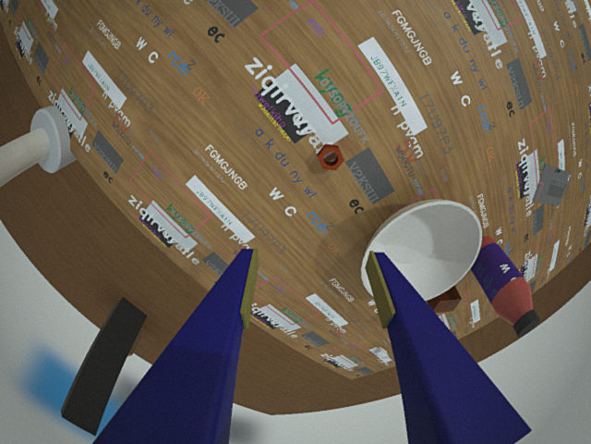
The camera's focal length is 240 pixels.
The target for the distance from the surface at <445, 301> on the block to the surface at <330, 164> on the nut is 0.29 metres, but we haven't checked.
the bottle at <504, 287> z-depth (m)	0.17
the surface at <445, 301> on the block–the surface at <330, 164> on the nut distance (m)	0.236
